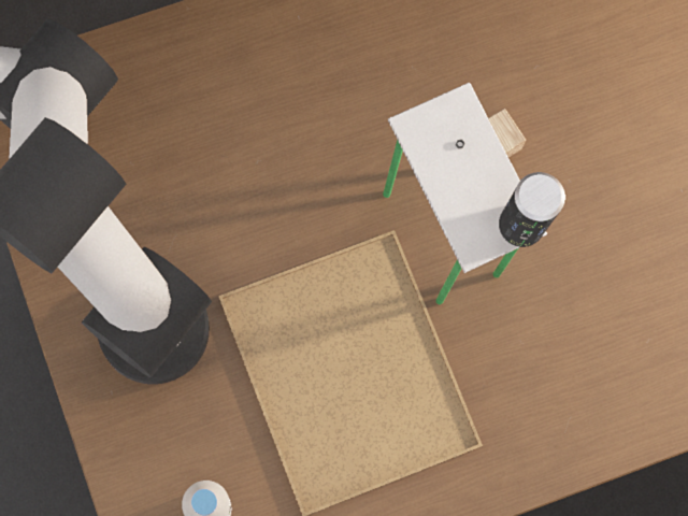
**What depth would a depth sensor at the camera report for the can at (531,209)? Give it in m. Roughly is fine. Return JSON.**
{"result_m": 1.7}

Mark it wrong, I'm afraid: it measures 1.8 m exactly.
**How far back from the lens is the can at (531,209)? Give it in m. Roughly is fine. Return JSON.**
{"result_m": 1.8}

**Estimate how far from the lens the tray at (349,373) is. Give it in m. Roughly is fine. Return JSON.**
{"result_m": 2.2}

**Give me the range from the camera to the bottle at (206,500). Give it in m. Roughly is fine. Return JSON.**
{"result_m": 2}

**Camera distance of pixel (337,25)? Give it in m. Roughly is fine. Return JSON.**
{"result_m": 2.3}

